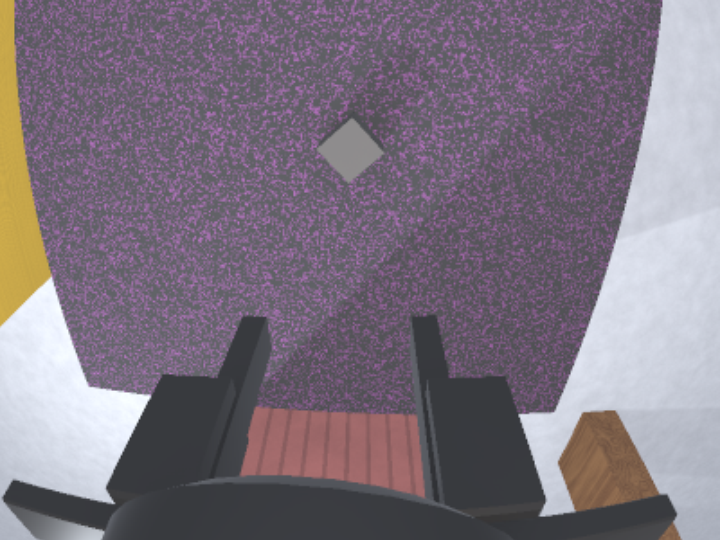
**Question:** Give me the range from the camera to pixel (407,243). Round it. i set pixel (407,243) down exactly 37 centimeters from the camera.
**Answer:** 37 centimeters

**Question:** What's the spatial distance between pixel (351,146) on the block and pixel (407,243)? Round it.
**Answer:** ~10 centimeters

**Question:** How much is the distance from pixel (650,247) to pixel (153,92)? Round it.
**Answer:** ~137 centimeters

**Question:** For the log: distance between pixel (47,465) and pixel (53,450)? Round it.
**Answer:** ~18 centimeters

